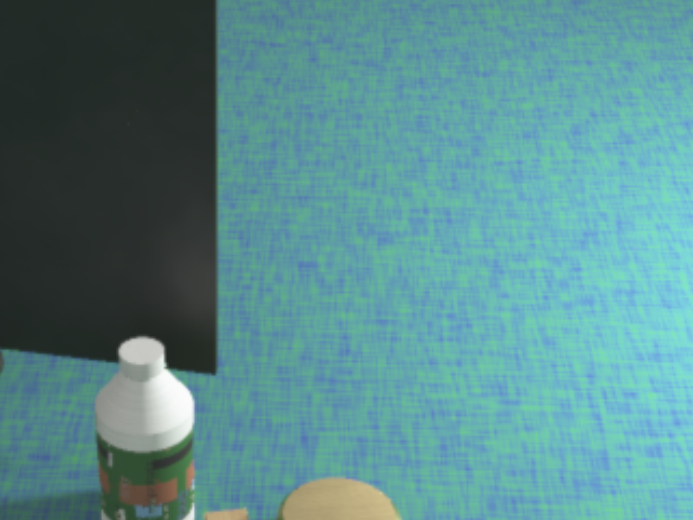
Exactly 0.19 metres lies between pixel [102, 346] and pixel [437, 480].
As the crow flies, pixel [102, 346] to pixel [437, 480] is 0.19 metres.
